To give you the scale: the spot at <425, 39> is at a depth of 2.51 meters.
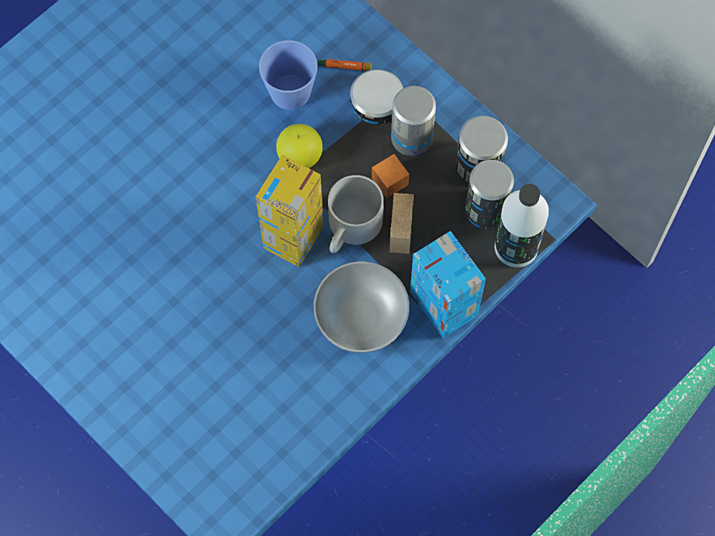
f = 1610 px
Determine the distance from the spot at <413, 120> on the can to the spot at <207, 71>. about 0.27 meters
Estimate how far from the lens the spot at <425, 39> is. 2.51 meters
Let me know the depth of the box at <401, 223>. about 1.76 meters
